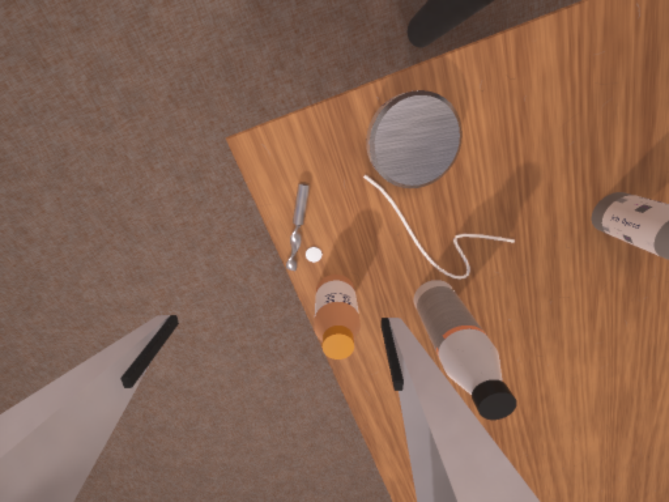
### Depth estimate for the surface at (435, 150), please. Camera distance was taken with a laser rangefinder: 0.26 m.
0.26 m.

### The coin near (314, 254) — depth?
About 0.328 m.

